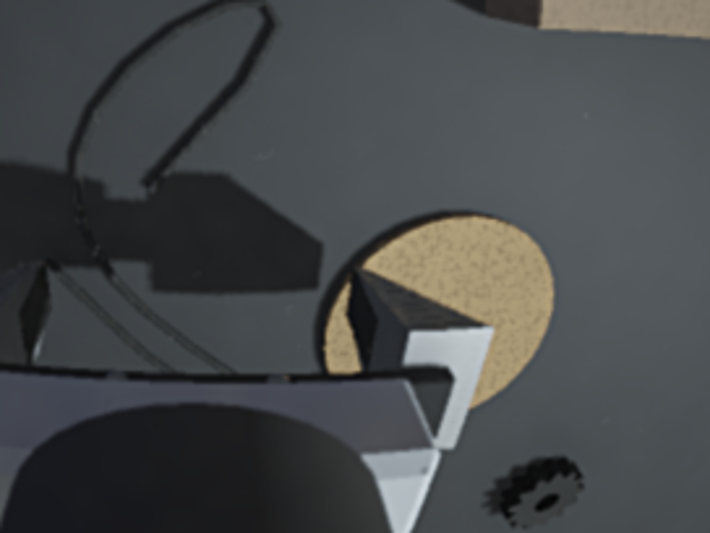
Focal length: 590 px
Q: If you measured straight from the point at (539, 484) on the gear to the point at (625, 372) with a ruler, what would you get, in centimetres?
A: Around 6.4 cm, point to point.
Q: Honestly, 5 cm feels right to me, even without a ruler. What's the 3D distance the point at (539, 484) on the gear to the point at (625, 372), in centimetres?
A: approx 6.4 cm
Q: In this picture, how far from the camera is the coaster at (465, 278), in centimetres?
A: 20.1 cm.
